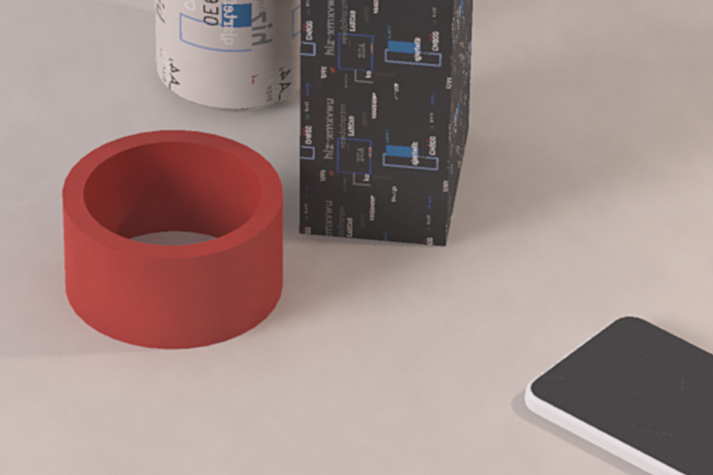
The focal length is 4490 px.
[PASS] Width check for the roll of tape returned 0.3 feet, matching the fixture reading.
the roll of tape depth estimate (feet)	6.1
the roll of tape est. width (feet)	0.3
